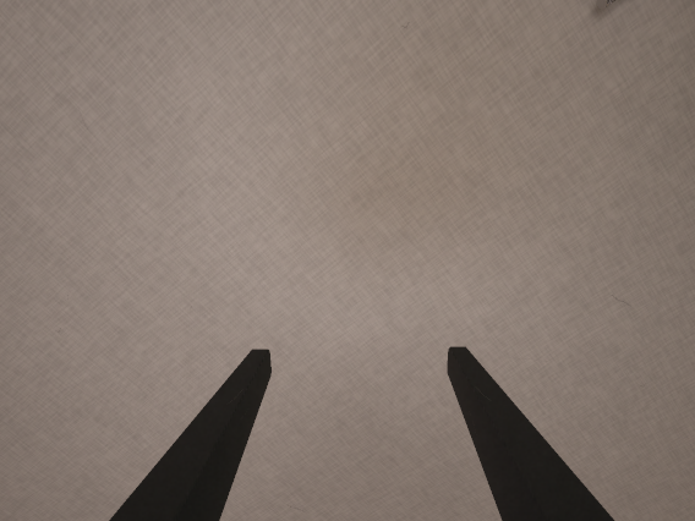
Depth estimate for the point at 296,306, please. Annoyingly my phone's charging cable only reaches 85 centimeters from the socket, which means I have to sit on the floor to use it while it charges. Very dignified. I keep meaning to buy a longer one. 26.7 centimeters
